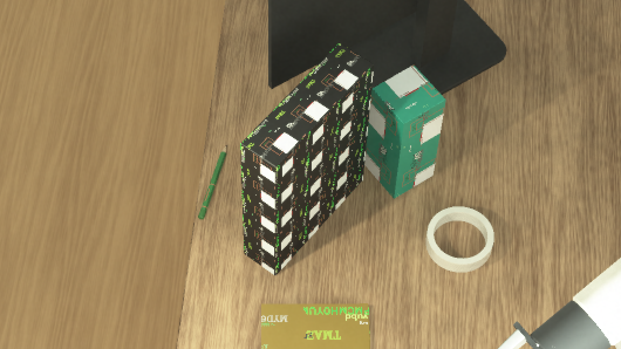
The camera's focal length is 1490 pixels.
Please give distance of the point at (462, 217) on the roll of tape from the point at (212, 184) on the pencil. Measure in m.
Approximately 0.36 metres.

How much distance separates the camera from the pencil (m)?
The pencil sits about 2.15 metres away.

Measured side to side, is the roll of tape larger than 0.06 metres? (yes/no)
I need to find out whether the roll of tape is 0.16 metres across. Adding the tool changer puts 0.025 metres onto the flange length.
Yes

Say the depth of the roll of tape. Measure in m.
Roughly 2.13 metres.

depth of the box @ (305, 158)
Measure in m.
Depth: 1.91 metres.

